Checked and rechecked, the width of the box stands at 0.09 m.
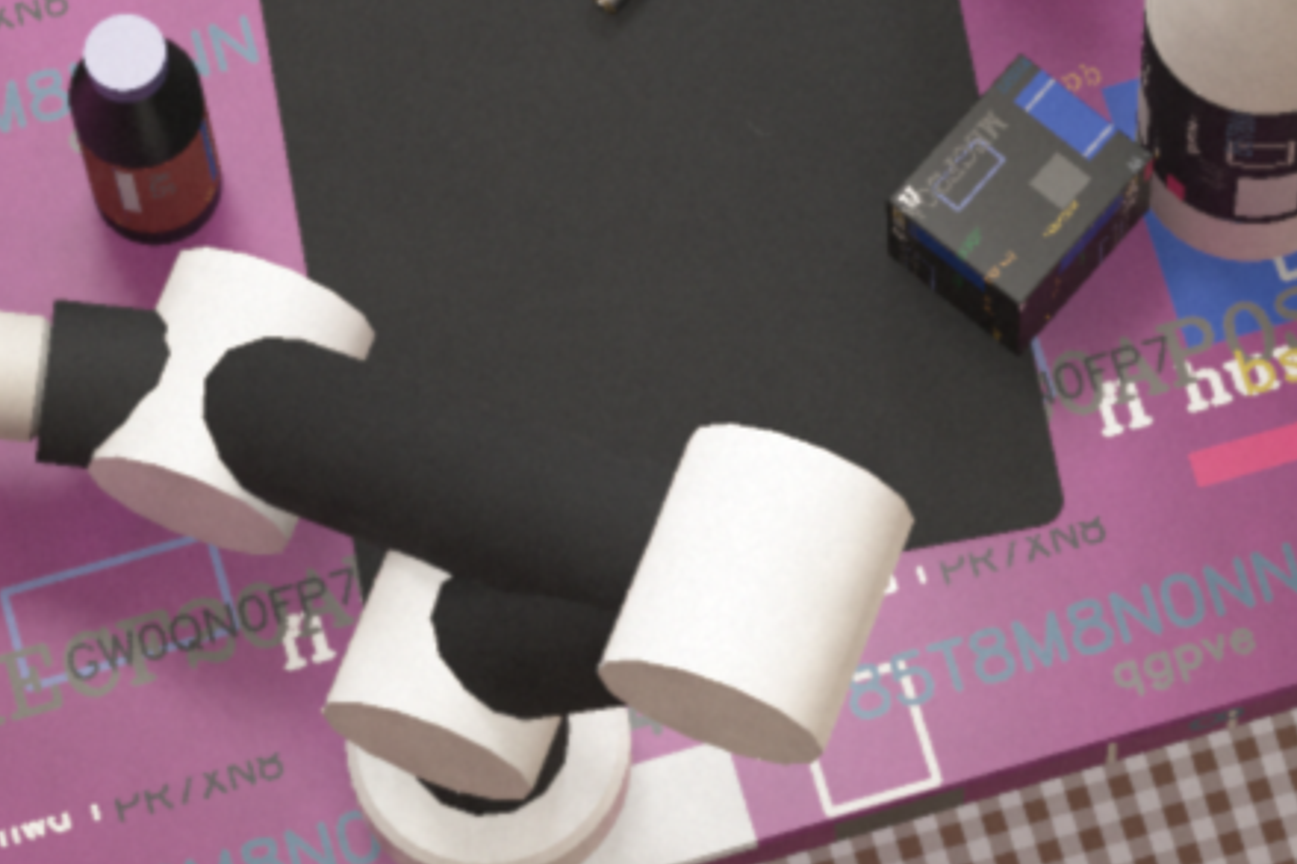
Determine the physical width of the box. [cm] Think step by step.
Real size ≈ 9.0 cm (your figure)
There's nothing to calculate: the width is 9.0 cm.
